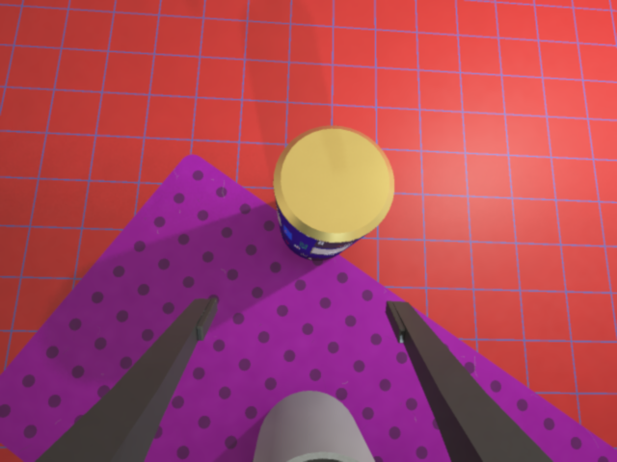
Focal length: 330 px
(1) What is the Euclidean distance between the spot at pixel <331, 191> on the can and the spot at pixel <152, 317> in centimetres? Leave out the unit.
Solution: 19.5
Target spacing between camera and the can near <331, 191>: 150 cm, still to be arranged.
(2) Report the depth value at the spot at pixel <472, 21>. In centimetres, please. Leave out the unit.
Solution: 34.3
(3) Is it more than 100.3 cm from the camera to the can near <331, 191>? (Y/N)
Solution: N
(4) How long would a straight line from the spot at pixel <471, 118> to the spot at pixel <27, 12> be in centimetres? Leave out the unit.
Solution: 43.8
